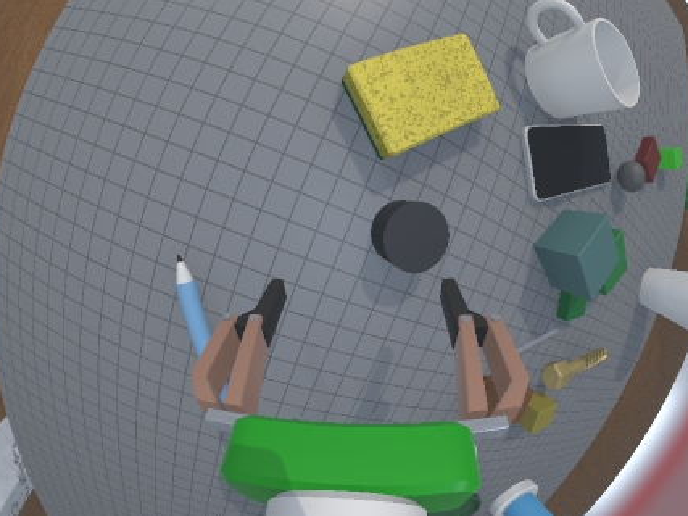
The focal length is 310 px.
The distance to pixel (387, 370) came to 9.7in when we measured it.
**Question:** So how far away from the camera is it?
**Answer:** 9.7in

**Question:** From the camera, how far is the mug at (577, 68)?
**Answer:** 6.3in

